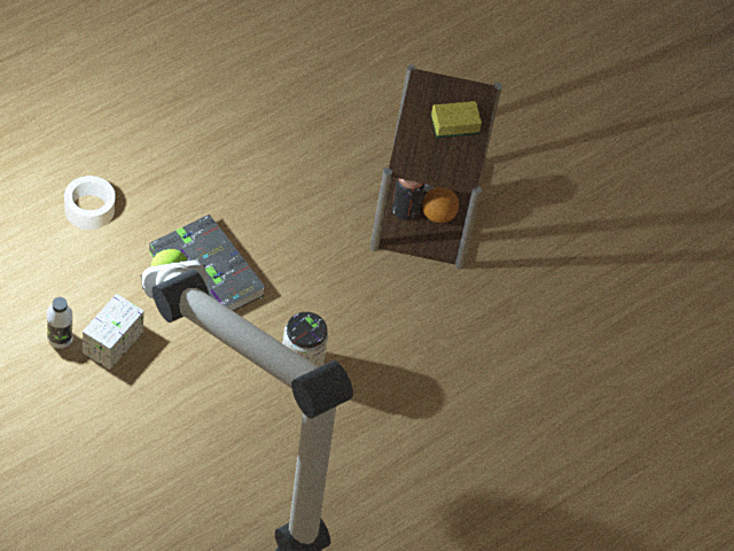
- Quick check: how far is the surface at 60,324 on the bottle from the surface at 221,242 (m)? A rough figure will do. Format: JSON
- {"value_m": 0.4}
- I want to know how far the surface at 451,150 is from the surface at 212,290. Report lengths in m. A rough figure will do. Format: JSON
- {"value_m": 0.6}
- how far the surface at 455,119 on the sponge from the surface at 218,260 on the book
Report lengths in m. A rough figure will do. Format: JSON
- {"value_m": 0.6}
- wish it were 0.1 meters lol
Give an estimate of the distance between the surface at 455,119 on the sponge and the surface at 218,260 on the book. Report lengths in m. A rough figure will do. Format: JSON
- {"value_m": 0.6}
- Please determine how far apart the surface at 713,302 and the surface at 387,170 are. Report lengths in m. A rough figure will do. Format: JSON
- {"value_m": 0.8}
